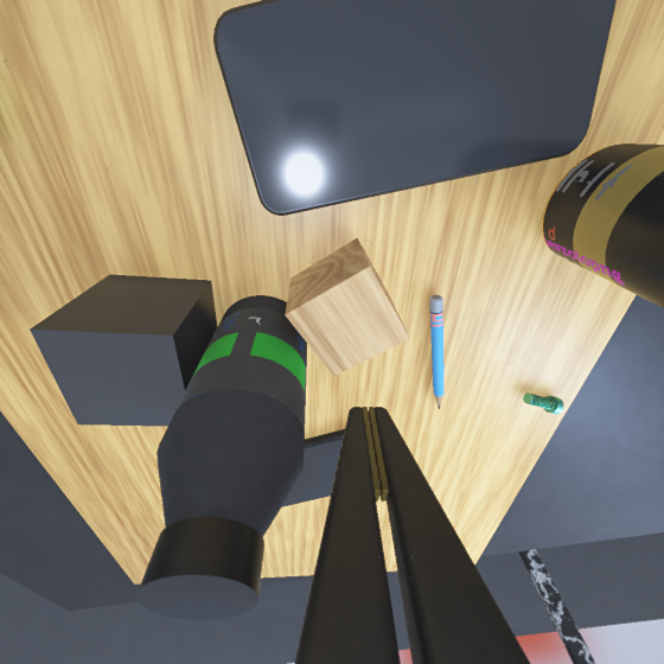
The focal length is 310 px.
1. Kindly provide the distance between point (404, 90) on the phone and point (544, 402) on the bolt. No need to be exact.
8 inches
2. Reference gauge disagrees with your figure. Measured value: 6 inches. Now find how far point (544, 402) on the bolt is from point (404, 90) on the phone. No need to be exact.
6 inches
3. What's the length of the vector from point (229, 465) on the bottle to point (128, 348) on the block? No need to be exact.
2 inches
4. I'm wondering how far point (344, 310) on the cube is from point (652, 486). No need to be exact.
11 inches
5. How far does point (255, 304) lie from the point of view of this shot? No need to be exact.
5 inches
